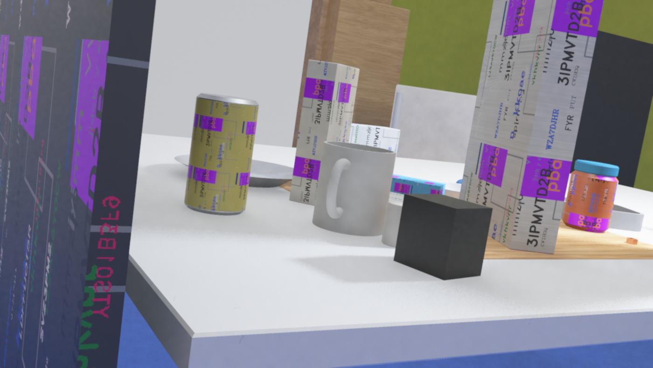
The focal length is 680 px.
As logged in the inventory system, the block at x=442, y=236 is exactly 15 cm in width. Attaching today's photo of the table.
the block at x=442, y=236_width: 15 cm
